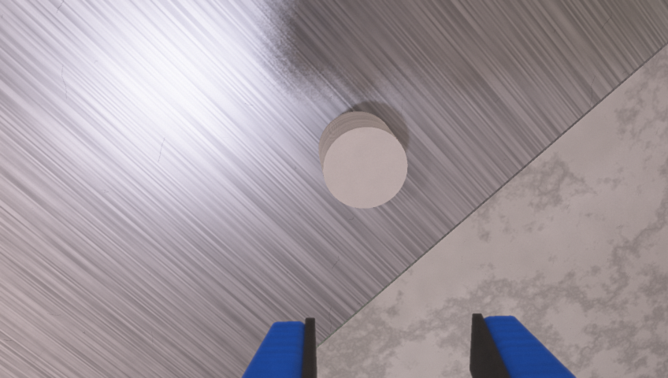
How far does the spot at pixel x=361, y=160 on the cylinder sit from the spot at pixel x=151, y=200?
approx. 9.4 centimetres
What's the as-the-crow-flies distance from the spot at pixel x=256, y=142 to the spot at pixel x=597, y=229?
approx. 88.6 centimetres
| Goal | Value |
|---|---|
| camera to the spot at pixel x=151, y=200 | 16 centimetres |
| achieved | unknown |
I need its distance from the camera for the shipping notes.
approx. 26.5 centimetres
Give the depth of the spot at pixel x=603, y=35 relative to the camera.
approx. 25.9 centimetres
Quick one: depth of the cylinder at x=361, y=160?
approx. 23.7 centimetres
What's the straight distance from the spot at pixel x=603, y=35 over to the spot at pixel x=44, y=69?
approx. 22.7 centimetres
